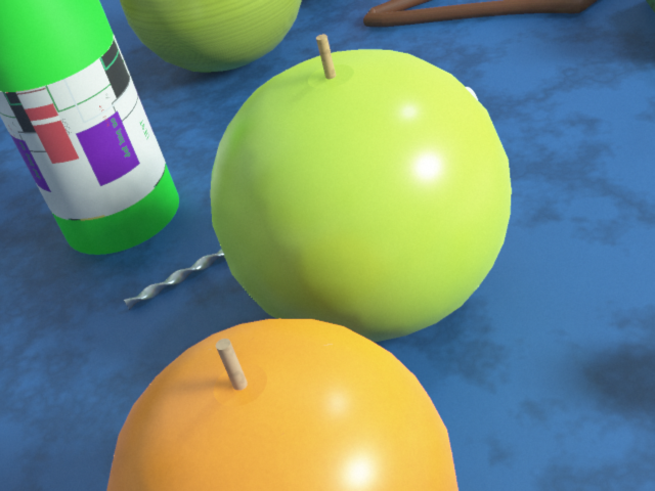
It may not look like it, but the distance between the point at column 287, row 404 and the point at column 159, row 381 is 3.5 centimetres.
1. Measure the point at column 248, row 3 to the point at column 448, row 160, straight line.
about 20.4 centimetres
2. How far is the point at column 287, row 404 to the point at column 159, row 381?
3.5 centimetres
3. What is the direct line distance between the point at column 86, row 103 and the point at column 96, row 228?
about 5.3 centimetres
